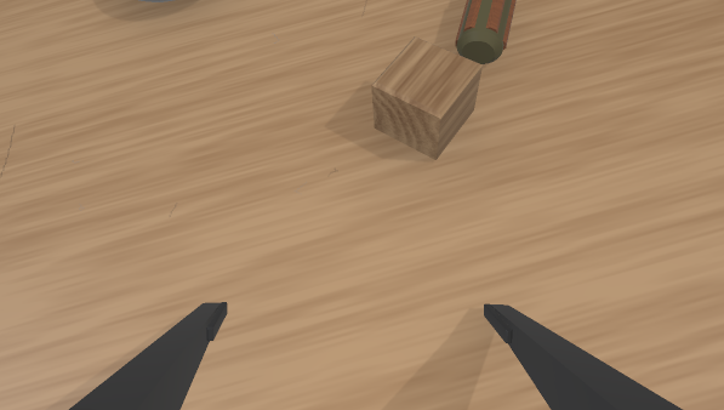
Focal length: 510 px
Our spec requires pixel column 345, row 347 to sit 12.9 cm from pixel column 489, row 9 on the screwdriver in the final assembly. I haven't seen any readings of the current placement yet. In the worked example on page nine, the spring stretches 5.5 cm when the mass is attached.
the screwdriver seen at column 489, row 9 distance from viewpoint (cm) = 22.3
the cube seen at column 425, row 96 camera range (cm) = 19
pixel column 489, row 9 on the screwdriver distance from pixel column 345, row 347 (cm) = 15.5
